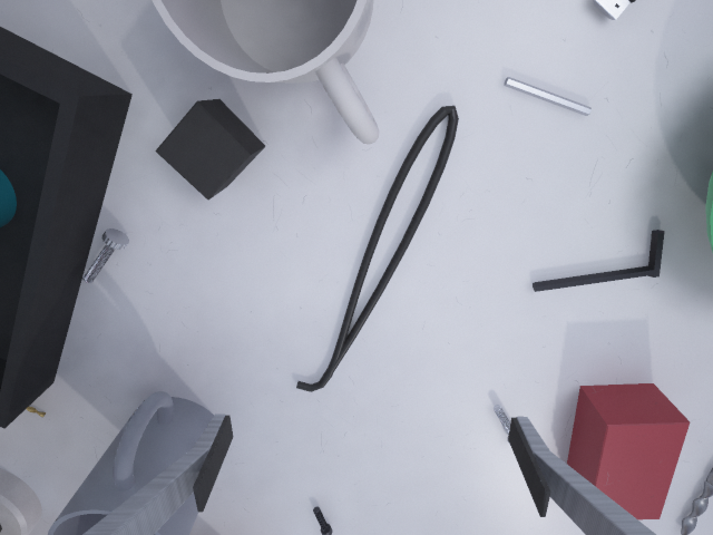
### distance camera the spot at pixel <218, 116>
~20.8 centimeters

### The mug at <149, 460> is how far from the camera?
~26.3 centimeters

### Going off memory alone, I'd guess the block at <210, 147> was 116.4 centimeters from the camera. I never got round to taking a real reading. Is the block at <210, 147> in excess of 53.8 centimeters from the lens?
No

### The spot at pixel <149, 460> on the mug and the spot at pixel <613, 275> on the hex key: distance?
~31 centimeters

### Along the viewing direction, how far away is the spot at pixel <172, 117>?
~23.3 centimeters

